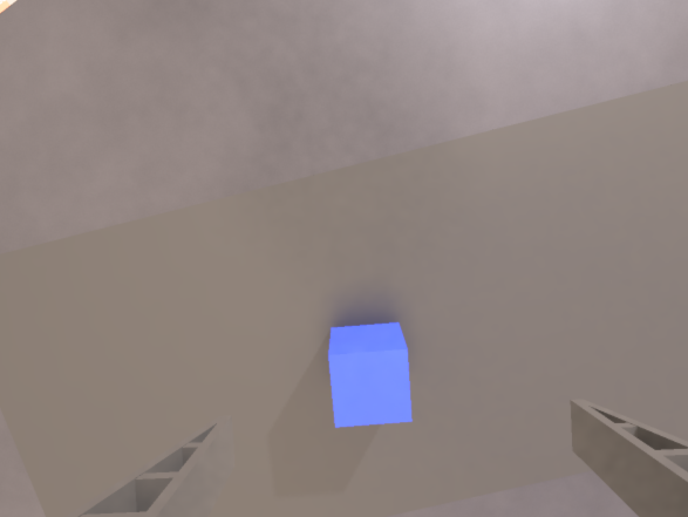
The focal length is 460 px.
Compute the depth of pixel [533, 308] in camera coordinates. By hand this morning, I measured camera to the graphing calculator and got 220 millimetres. 317 millimetres.
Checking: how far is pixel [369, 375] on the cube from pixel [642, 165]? 225 millimetres.
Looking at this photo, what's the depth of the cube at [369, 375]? 277 millimetres.
